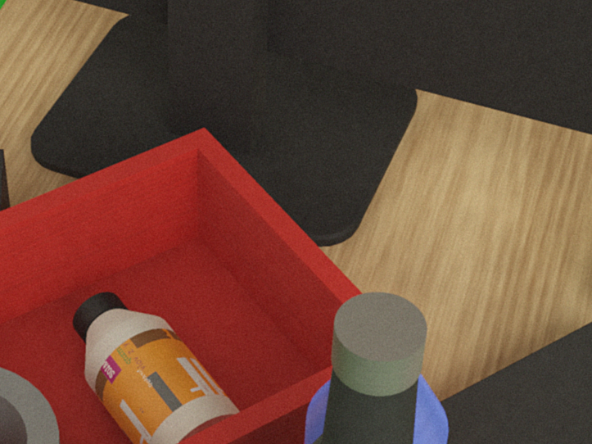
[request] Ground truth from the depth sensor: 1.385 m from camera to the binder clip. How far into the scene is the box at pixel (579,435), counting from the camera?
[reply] 0.84 m
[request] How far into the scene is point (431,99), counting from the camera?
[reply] 1.066 m
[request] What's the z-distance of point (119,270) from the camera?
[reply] 0.936 m
